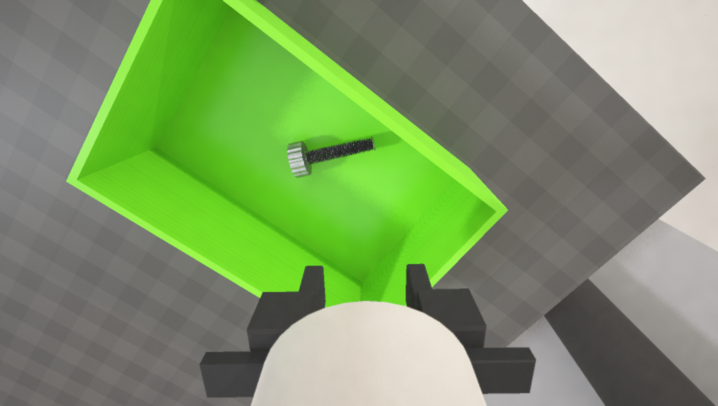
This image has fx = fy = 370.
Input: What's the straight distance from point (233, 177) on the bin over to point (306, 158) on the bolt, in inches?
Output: 2.5
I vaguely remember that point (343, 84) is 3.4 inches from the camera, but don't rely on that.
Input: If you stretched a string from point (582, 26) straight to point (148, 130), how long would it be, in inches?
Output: 48
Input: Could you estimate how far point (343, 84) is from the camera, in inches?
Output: 6.7
